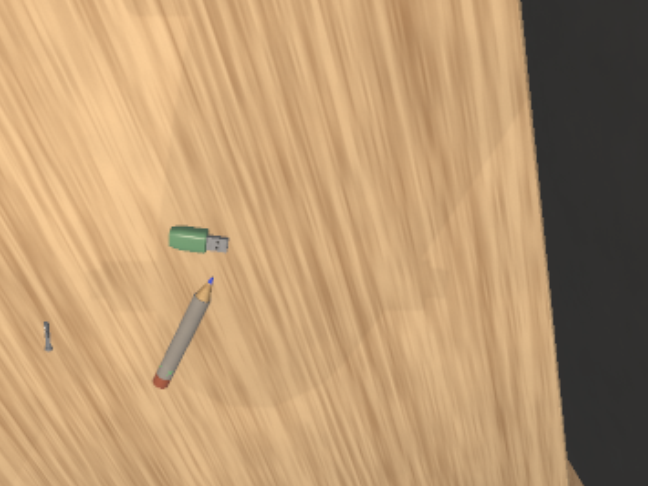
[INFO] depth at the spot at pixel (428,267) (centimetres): 33.6
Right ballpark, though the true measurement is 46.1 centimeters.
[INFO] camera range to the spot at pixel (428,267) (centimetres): 46.1
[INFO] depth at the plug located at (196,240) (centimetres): 42.4
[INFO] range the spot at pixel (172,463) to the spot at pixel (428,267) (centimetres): 32
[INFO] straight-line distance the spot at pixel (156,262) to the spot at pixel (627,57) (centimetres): 59.2
